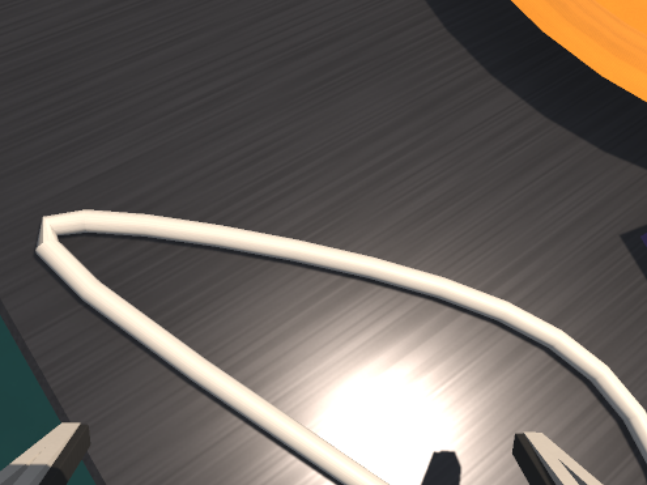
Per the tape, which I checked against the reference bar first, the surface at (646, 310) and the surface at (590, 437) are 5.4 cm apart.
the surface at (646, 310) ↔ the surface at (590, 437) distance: 5.4 cm
